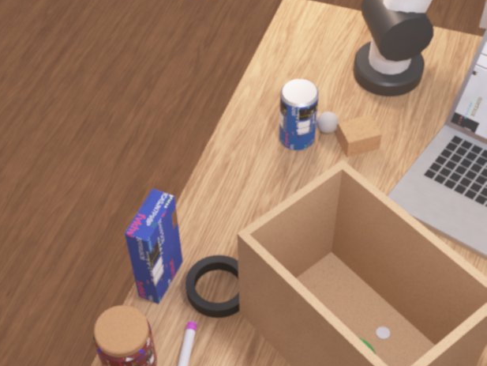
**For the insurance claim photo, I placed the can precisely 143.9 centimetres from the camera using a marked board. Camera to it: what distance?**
143.9 centimetres.

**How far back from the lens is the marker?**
127.4 centimetres.

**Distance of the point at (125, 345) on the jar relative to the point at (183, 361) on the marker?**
12.6 centimetres.

